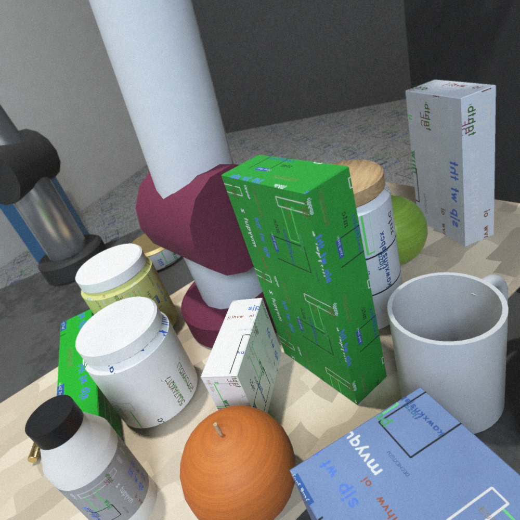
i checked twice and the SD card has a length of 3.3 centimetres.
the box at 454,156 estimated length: 16.5 centimetres
